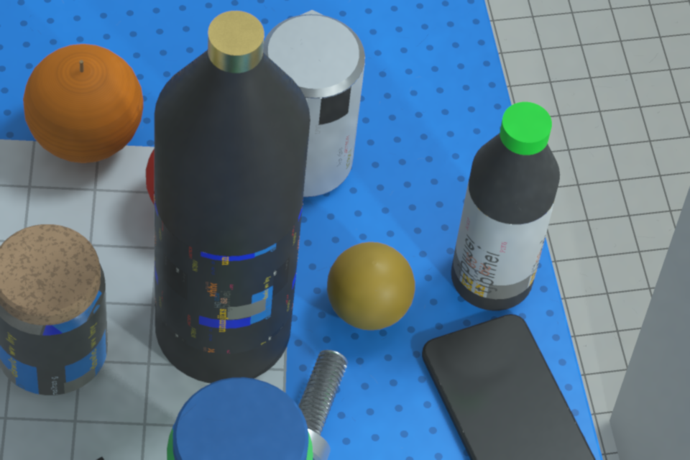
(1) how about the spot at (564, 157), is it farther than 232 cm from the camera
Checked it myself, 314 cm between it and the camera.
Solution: yes
